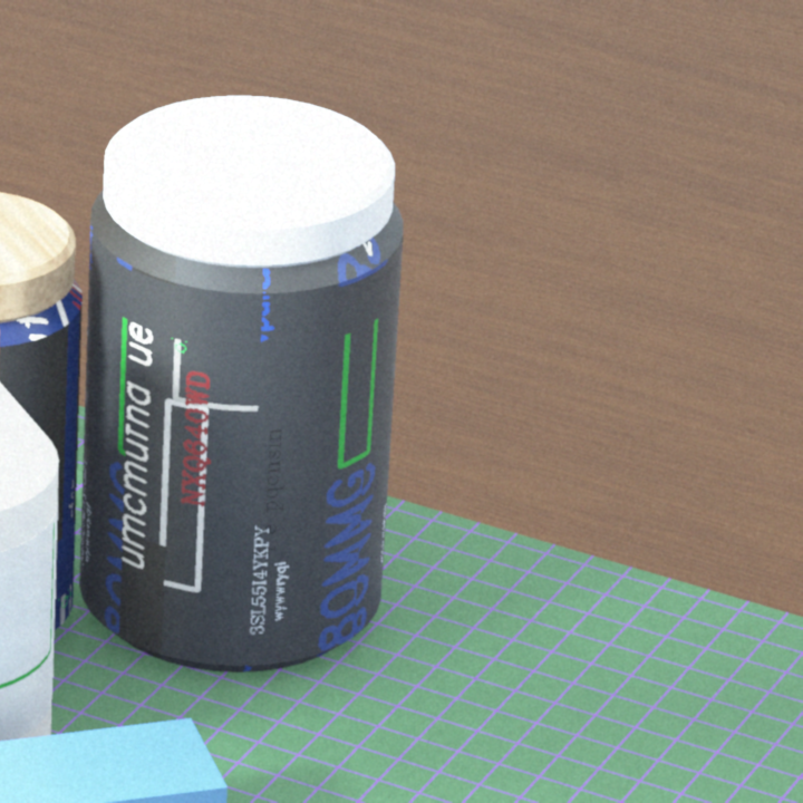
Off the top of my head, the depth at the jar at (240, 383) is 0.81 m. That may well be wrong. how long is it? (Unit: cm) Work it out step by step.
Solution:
Distance: about 158.9 cm
Edges: (229, 672), (252, 97)
Size in the image = sqrt((252 - 229)^2 + (672 - 97)^2) = 575 px
Focal length: about 5600 px
Actual size = distance * size in the image / focal length = 158.9 * 575 / 5600 = 16.3 cm
